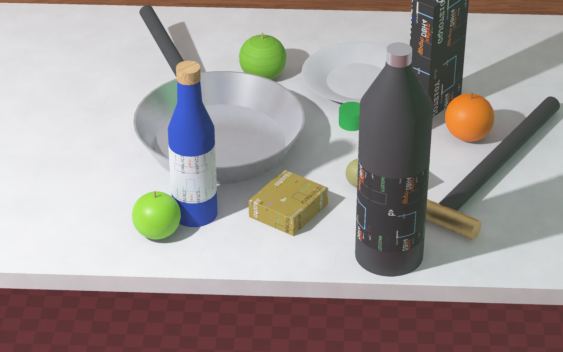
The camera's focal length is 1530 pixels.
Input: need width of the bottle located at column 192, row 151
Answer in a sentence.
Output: That'd be about 0.06 metres.
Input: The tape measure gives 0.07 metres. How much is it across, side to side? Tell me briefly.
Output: 0.07 metres wide.
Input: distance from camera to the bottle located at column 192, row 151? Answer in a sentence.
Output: The depth is 2.31 metres.
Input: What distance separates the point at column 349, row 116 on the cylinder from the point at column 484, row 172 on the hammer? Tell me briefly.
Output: Straight line: 0.26 metres.
